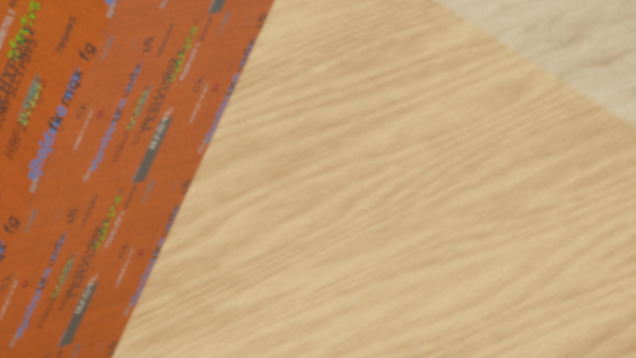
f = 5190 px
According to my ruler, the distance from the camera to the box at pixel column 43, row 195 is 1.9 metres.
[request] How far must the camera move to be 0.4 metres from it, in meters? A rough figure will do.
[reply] 1.5 metres.
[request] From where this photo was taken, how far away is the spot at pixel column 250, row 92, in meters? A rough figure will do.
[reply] About 2.4 metres.
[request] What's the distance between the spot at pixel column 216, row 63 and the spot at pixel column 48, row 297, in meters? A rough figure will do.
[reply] About 0.1 metres.
